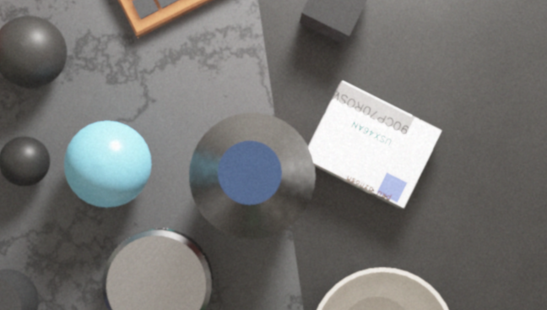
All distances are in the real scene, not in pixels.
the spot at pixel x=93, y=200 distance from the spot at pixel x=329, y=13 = 0.231 m
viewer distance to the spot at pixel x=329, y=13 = 0.672 m
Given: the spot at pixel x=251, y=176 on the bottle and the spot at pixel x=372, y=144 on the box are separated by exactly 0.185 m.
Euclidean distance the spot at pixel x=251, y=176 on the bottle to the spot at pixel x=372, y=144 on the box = 0.185 m
